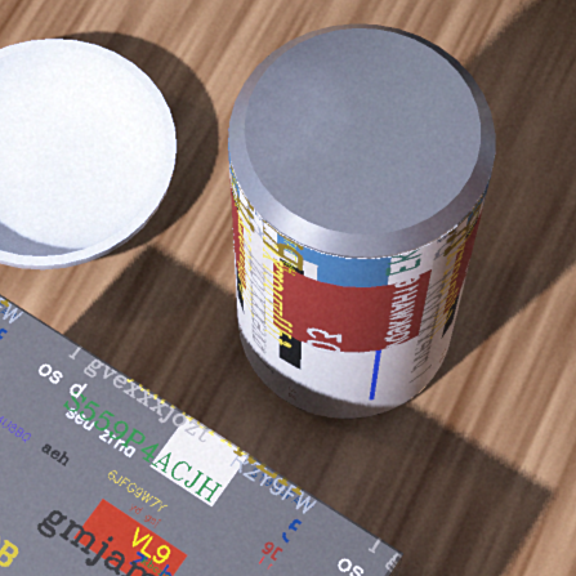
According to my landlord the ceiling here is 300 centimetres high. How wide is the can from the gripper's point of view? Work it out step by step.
Distance from the camera ~ 41.9 cm
Edges: (232, 220), (478, 220)
Apparent size = 478 - 232 = 246 px
Focal length ~ 1650 px
Actual size = distance from the camera * apparent size / focal length = 41.9 * 246 / 1650 = 6.2 cm
